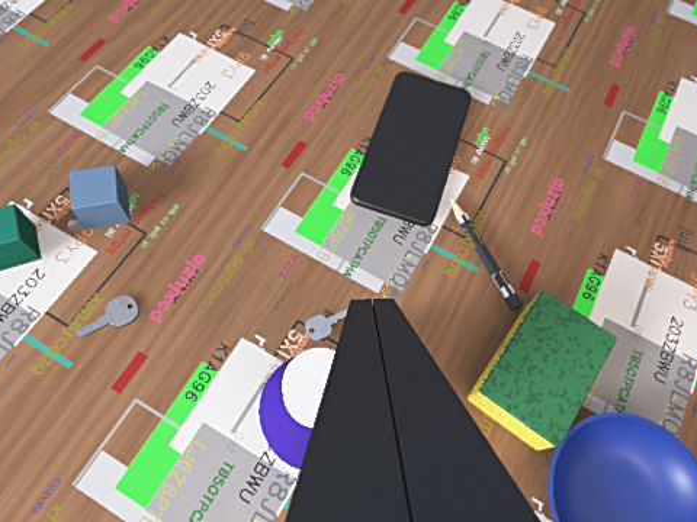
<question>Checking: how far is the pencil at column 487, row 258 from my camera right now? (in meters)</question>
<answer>0.437 m</answer>
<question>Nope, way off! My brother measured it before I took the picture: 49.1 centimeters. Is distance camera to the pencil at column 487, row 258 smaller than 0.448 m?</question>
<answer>no</answer>
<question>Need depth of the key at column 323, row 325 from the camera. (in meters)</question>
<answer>0.46 m</answer>
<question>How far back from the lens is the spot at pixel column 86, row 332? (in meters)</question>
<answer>0.441 m</answer>
